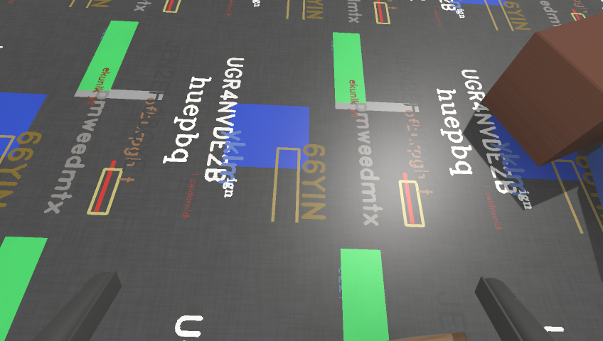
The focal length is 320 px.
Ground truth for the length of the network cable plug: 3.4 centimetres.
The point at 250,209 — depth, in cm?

The distance between the lens and the point at 250,209 is 16 centimetres.

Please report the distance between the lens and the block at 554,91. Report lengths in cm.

The block at 554,91 is at a depth of 16 centimetres.

